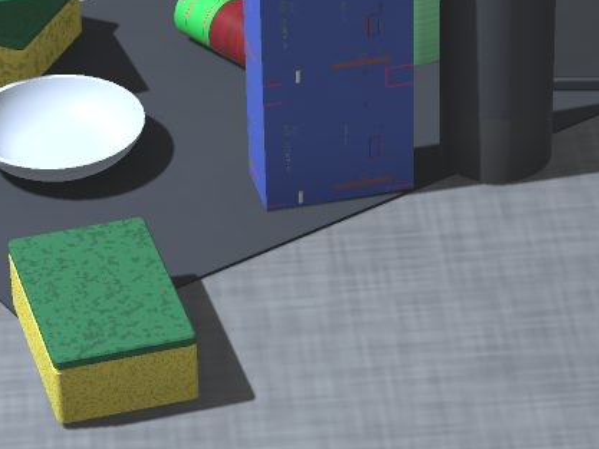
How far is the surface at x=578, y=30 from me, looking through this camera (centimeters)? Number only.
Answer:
186
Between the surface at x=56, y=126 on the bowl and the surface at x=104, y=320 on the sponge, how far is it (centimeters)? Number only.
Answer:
23
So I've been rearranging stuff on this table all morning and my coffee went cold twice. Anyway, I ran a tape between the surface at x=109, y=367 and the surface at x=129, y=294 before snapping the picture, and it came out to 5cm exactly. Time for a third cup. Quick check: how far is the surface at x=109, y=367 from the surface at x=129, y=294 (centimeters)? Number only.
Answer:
5
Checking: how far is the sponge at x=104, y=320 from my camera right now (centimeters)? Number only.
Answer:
165
